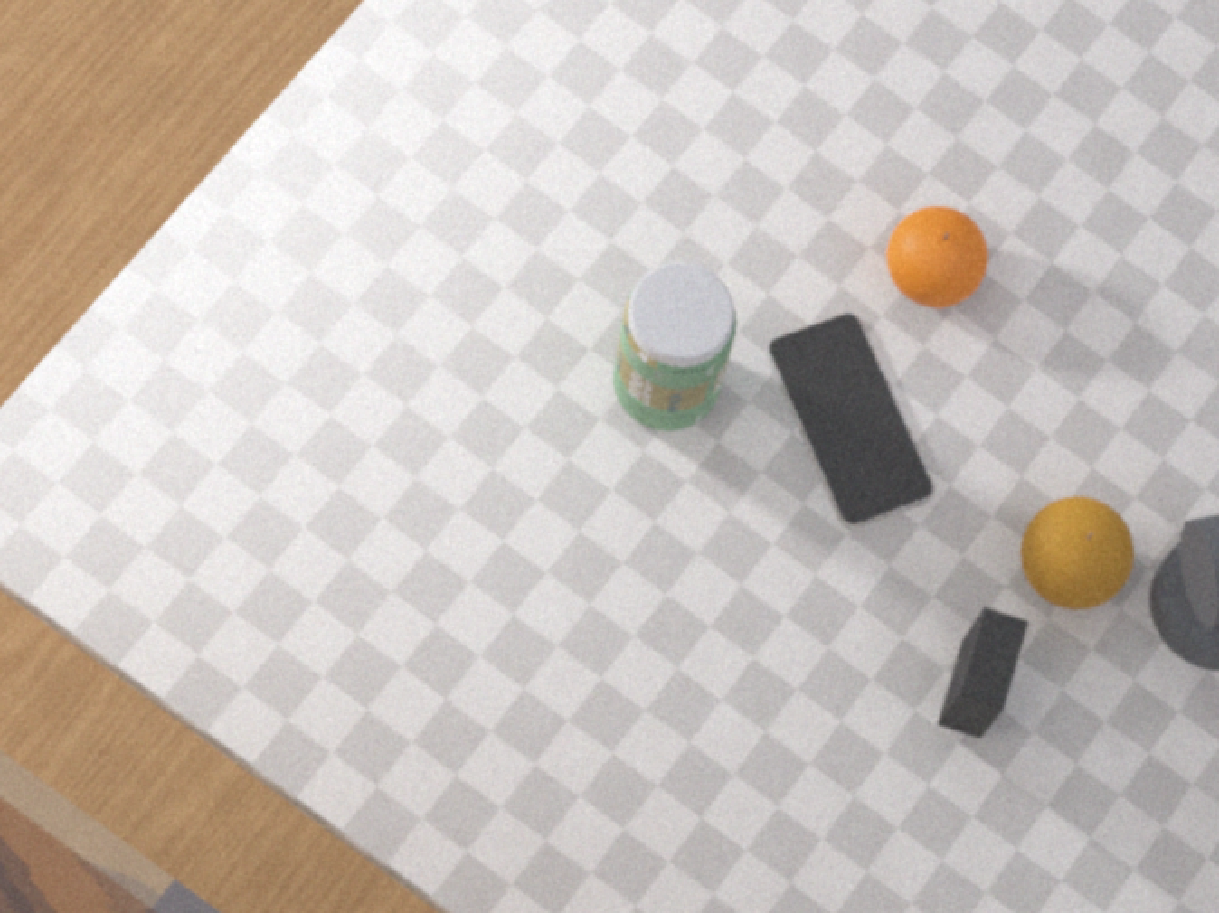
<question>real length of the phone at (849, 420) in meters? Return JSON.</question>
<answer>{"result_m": 0.15}</answer>
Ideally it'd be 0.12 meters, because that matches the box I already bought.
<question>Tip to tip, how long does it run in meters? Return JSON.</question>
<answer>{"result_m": 0.15}</answer>
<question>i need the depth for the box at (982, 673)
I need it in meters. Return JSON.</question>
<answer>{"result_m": 2.02}</answer>
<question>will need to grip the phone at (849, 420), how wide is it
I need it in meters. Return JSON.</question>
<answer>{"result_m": 0.07}</answer>
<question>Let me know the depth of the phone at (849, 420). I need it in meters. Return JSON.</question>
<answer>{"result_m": 2.15}</answer>
